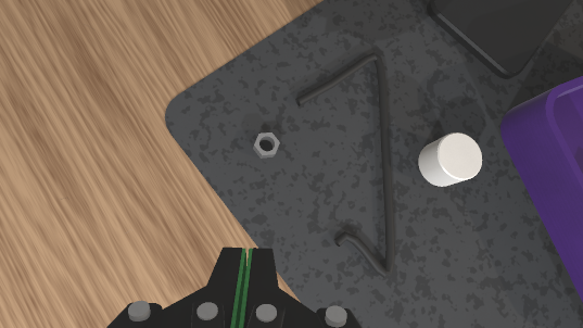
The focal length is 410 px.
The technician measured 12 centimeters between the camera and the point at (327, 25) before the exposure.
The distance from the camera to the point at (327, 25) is 12 centimeters.
